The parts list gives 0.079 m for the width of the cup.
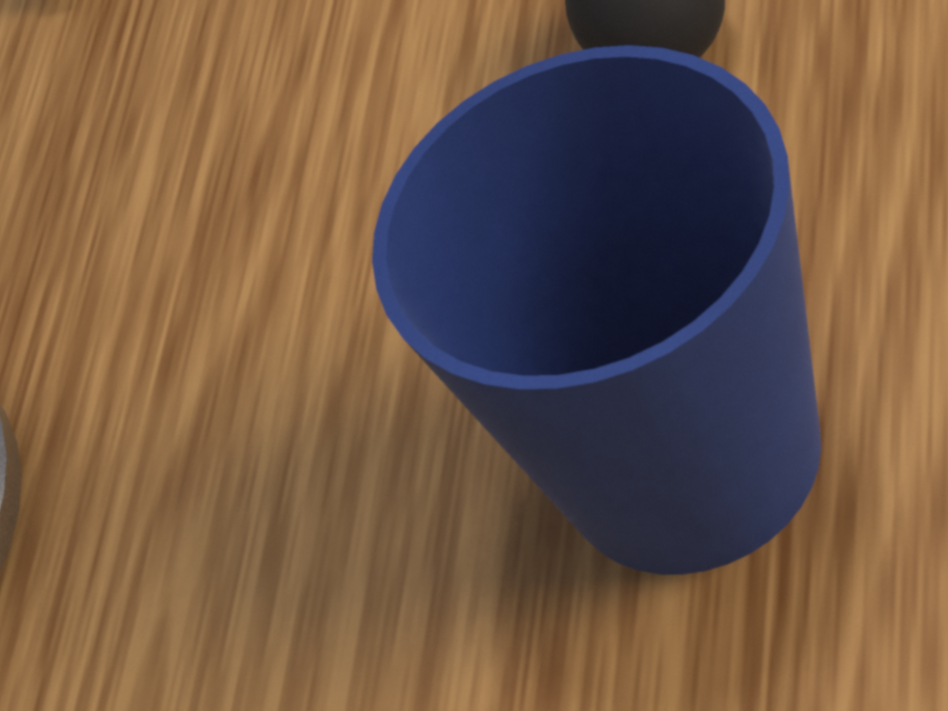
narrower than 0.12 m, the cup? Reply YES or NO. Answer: YES
